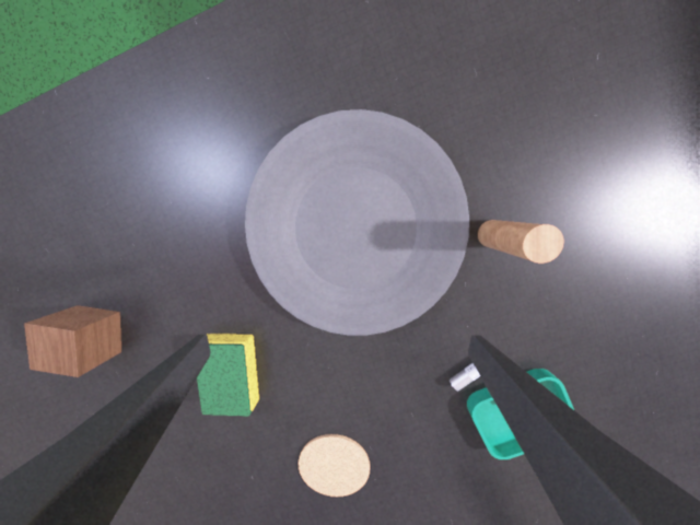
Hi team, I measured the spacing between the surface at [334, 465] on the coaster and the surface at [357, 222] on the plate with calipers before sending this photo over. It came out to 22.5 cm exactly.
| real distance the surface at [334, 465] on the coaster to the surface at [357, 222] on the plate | 22.5 cm |
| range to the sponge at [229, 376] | 21.8 cm |
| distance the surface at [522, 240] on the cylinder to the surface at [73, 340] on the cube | 31.2 cm |
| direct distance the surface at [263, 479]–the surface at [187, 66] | 36.1 cm |
